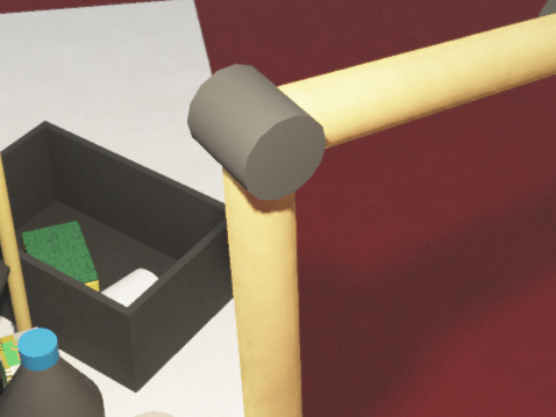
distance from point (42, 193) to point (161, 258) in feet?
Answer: Around 0.6 feet
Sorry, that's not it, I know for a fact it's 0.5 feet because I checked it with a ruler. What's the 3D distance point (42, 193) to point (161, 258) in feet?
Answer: 0.5 feet
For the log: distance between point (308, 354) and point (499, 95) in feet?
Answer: Around 2.8 feet
